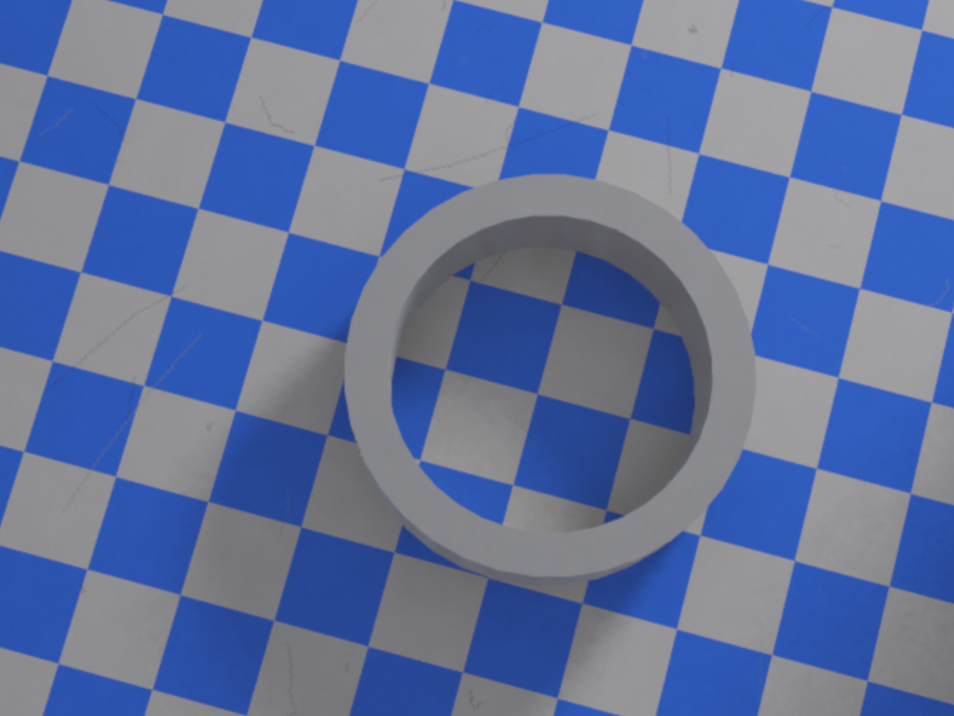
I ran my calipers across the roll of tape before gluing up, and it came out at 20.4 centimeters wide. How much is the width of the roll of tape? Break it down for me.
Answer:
Actual size = 20.4 cm (given)
No estimate is needed, so the answer is 20.4 cm.
